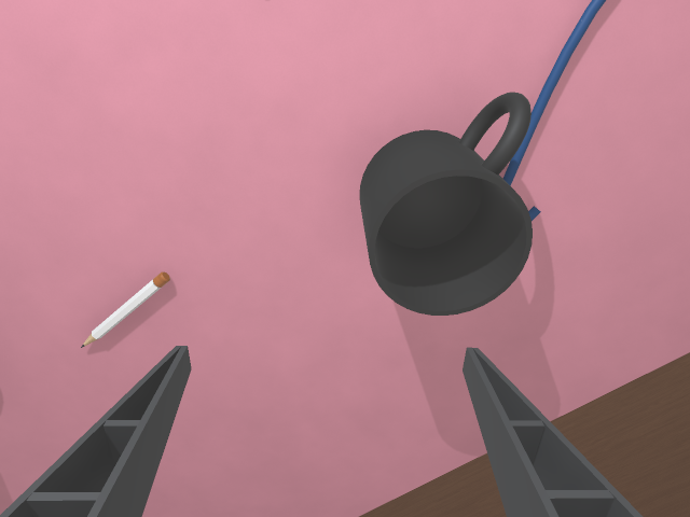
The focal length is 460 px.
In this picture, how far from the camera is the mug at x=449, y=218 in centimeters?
30.7
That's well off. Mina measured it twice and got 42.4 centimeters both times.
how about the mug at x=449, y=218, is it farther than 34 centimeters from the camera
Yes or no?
Yes.
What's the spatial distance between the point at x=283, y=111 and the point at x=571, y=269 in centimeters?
31.8
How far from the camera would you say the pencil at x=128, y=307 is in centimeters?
45.3
